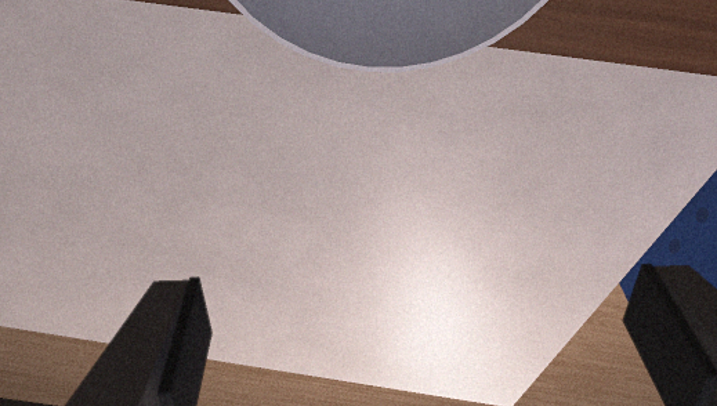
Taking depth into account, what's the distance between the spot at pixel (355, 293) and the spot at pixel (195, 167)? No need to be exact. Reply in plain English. The distance from the spot at pixel (355, 293) to the spot at pixel (195, 167) is 17 centimetres.
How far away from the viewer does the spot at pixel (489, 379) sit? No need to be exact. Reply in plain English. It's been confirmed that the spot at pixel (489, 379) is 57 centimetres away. Along the camera's viewing axis, the spot at pixel (489, 379) is 57 centimetres out.
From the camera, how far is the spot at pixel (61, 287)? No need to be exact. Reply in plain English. The camera depth at the spot at pixel (61, 287) is 47 centimetres.
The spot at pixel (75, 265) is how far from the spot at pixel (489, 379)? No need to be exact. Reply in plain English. The direct distance between the spot at pixel (489, 379) and the spot at pixel (75, 265) works out to 37 centimetres.
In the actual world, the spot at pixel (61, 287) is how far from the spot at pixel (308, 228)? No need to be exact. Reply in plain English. The segment joining the spot at pixel (61, 287) and the spot at pixel (308, 228) has a length of 20 centimetres.
